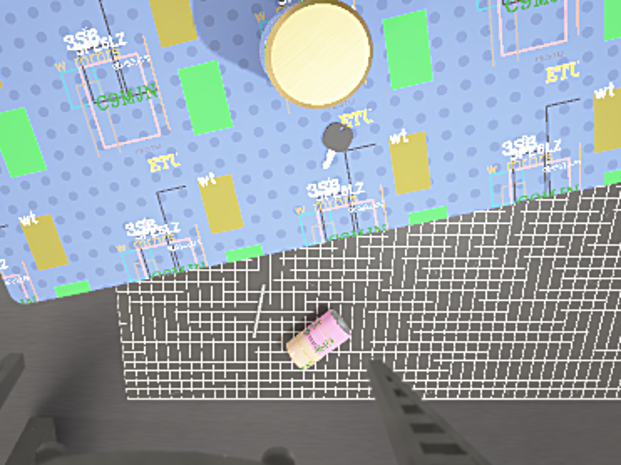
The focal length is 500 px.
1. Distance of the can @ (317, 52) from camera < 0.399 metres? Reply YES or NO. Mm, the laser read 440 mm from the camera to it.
NO
